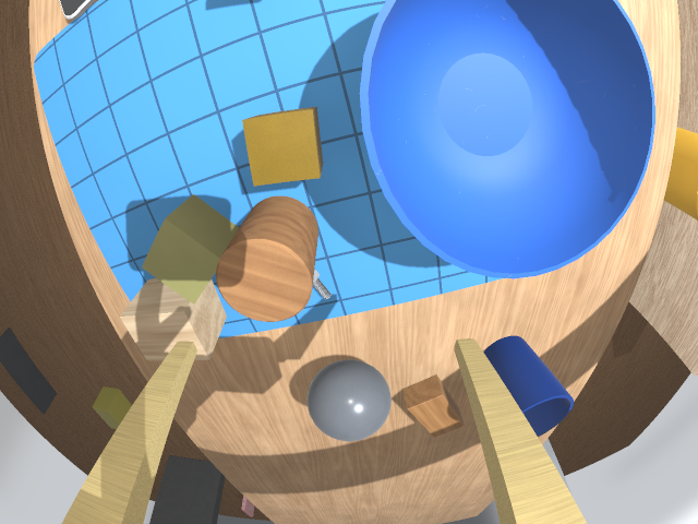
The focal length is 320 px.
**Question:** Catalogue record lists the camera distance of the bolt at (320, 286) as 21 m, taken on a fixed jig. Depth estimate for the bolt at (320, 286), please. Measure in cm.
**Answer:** I think there's been a mix-up: it looks like 21.1 centimetres, not 21 m.

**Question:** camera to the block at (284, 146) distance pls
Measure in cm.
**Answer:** 14 centimetres

